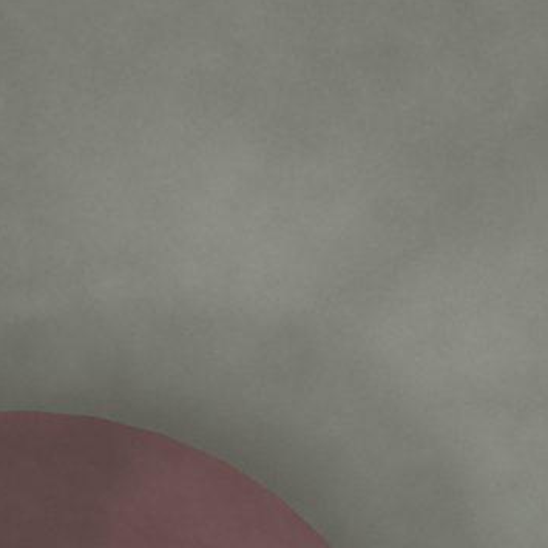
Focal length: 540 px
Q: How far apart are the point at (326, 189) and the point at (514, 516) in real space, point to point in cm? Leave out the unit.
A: 11
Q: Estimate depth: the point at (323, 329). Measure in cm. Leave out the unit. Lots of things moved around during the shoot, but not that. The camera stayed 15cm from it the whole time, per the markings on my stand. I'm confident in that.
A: 15
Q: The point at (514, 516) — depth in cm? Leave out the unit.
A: 16.5
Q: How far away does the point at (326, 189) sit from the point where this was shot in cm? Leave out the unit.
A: 14.4
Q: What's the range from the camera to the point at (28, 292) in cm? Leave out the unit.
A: 14.2
